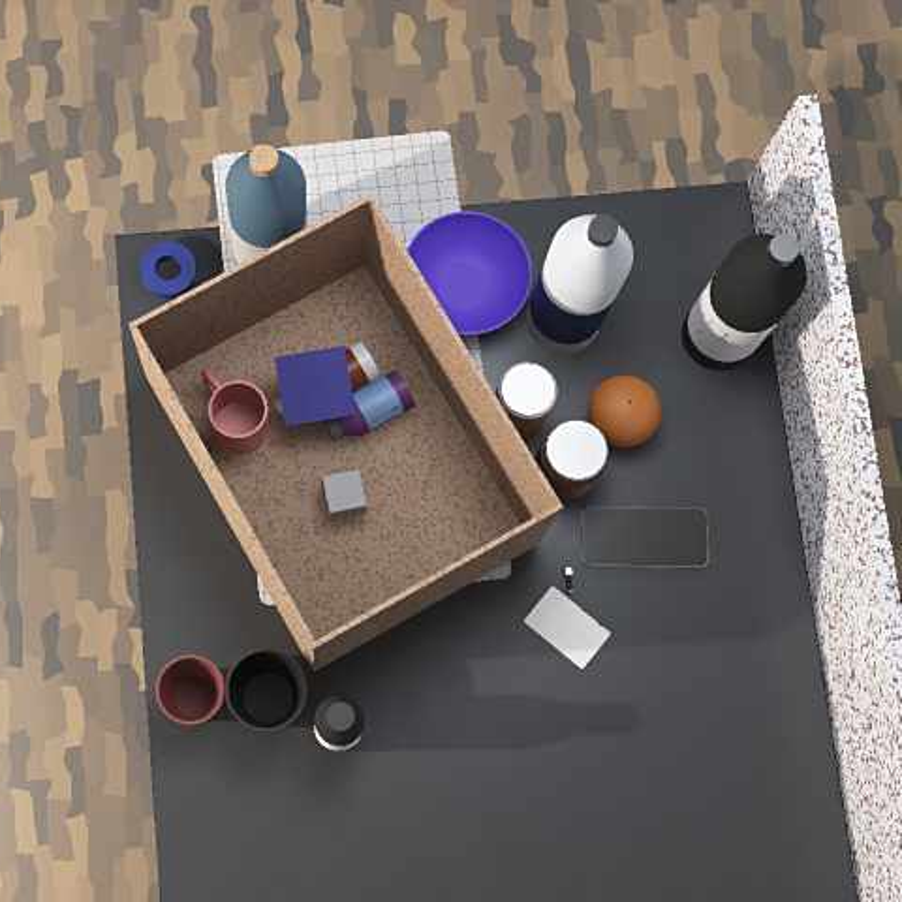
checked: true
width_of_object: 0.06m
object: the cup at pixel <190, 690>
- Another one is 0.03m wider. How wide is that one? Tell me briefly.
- That comes to 0.09m.
